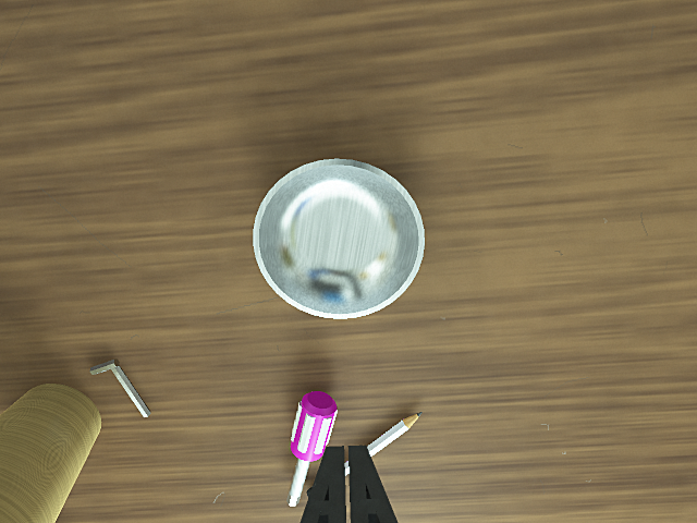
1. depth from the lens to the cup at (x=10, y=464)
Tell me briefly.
Maybe 0.27m.
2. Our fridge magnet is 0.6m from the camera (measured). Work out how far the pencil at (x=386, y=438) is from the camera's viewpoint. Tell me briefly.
Estimated at 0.34m.
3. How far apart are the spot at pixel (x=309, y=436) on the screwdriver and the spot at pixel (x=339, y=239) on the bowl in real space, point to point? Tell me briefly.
0.13m
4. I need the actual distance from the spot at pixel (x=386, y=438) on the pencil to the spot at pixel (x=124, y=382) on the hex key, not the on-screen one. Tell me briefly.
0.17m
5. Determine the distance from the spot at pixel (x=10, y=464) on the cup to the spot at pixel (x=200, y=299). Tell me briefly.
Close to 0.13m.
